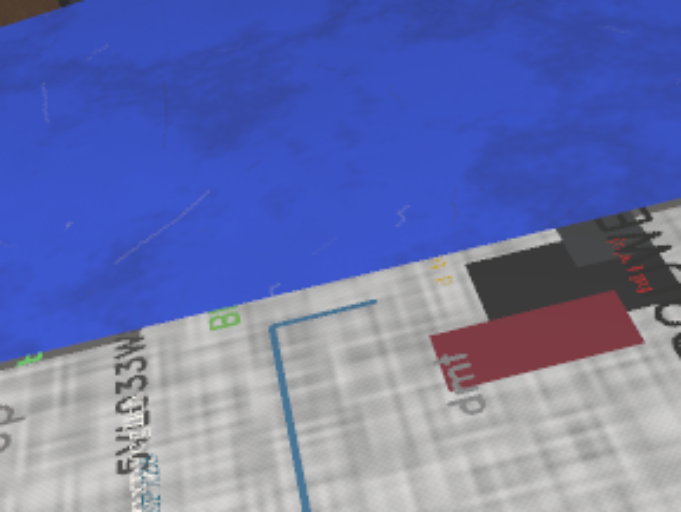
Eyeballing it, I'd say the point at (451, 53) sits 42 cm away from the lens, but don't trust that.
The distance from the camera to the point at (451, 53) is 35 cm.
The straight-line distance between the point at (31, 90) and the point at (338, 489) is 22 cm.
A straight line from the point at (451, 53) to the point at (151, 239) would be 12 cm long.
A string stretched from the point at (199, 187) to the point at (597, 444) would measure 15 cm.
